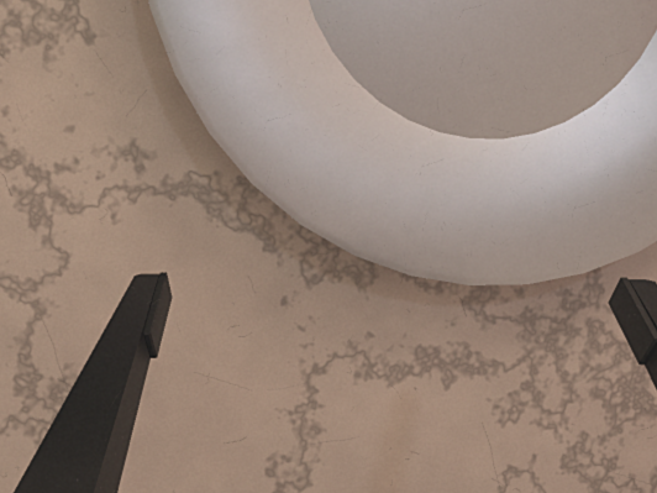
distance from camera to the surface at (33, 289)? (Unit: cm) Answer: Approx. 21.1 cm
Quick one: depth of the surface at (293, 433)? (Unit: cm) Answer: Approx. 23.4 cm
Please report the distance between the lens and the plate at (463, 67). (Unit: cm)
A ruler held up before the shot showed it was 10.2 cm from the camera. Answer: 10.2 cm
